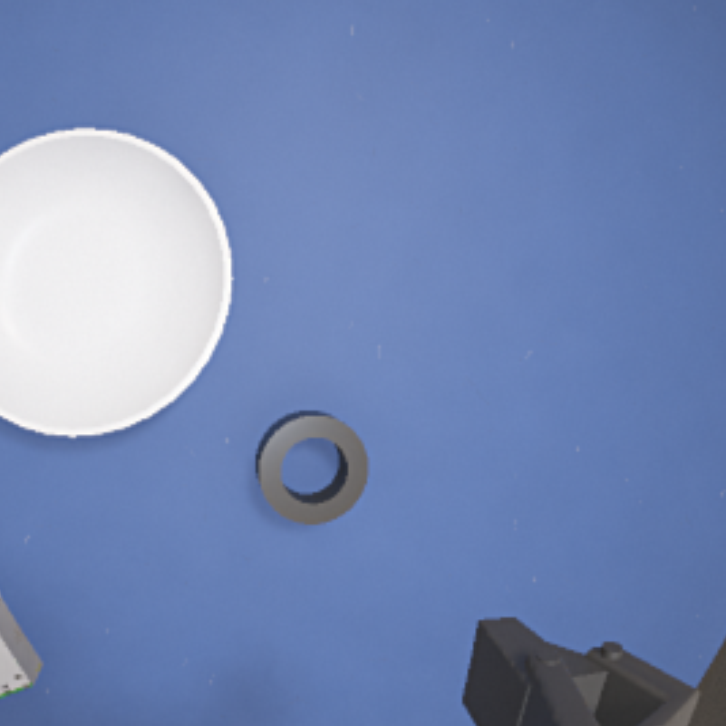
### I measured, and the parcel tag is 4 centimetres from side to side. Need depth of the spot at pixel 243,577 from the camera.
29 centimetres

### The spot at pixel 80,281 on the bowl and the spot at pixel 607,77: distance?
33 centimetres

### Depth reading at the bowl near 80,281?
25 centimetres

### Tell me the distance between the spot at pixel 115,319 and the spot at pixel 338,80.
17 centimetres

